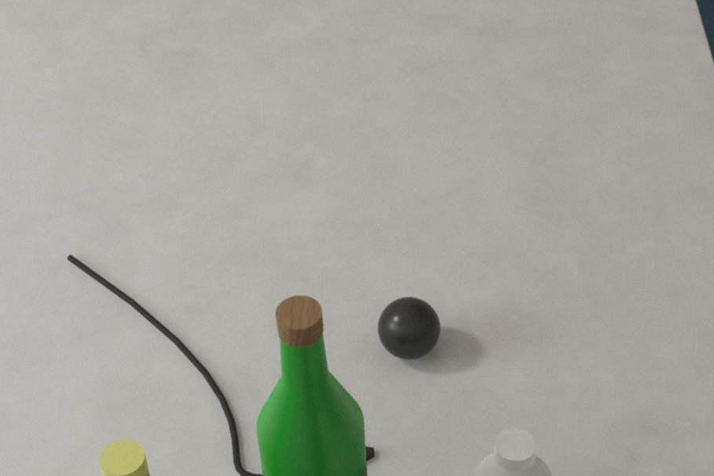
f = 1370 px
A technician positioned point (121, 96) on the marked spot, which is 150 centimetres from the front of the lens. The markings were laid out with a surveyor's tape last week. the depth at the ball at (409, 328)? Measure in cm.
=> 117 centimetres.
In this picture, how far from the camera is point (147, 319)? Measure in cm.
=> Depth: 125.1 centimetres.
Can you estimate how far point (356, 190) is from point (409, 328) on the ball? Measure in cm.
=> Straight line: 24.2 centimetres.
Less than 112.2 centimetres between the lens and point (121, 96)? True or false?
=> False.
